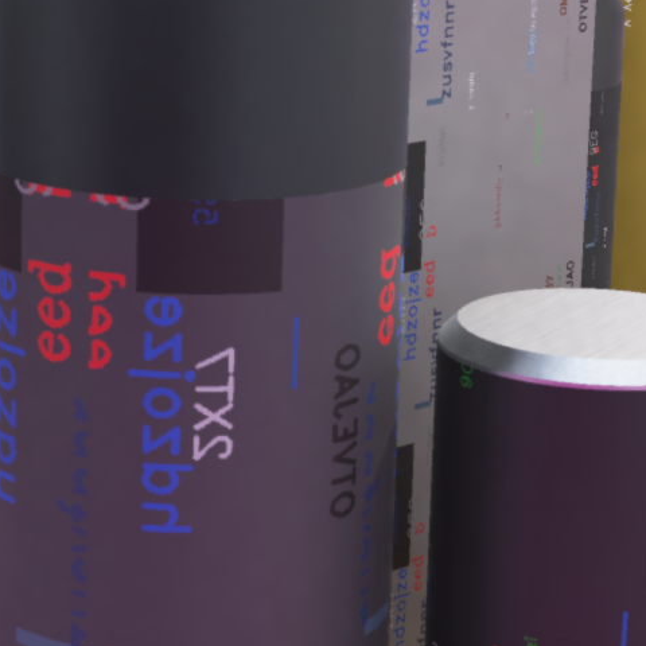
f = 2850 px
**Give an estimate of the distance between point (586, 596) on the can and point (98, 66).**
Roughly 0.144m.

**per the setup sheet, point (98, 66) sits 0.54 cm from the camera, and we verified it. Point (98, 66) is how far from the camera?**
About 0.535m, going by the photo. Is 0.54 cm a typo?

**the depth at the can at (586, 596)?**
0.57m from the camera.

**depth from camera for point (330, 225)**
0.55m.

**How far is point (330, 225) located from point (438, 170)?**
Just about 0.094m.

